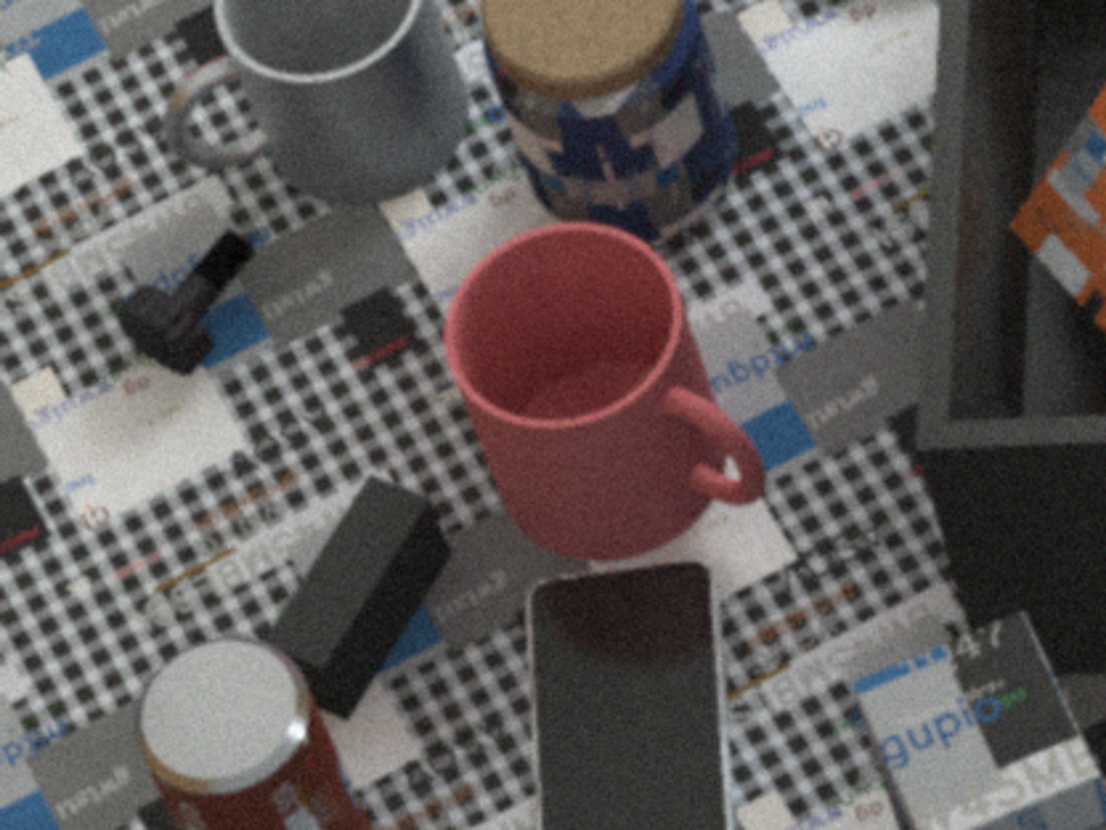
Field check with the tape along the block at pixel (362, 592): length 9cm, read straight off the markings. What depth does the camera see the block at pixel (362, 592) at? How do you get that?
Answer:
Real size = 9.0 cm (given)
Edge pixels: (305, 681), (421, 497)
Size in pixels = sqrt((421 - 305)^2 + (681 - 497)^2) = 218 px
Focal length ≈ 7230 px
Distance from the camera = focal length * real size / size in pixels = 7230 * 9.0 / 218 = 298.5 cm
